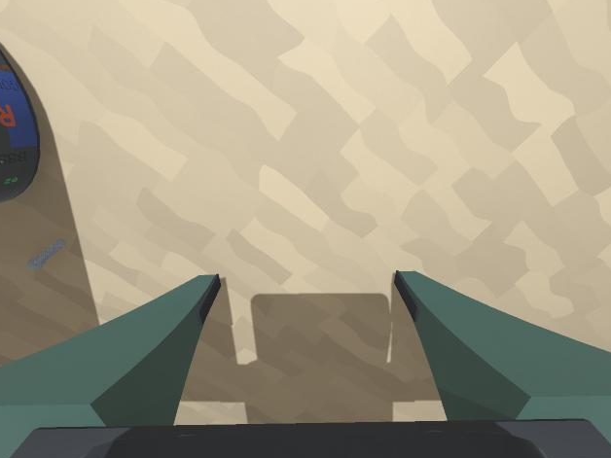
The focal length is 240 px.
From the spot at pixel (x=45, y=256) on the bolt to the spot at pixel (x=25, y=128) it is 50 mm.
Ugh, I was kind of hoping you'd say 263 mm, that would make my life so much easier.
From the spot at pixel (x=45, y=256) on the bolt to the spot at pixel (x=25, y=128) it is 50 mm.
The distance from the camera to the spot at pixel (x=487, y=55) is 65 mm.
